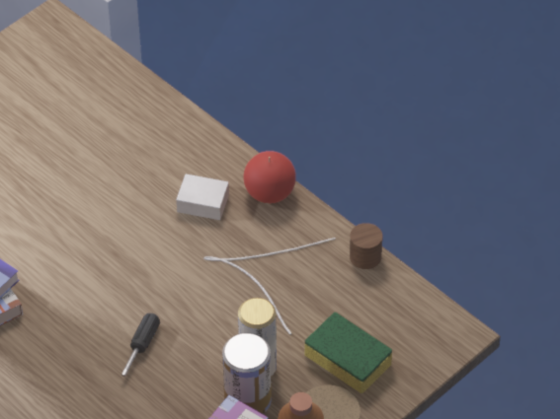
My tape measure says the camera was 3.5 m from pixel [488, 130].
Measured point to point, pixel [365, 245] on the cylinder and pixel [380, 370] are 0.15 m apart.
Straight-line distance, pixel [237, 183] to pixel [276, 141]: 0.94 m.
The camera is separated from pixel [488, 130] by 3.5 m.
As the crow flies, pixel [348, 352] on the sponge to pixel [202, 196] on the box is 0.26 m.
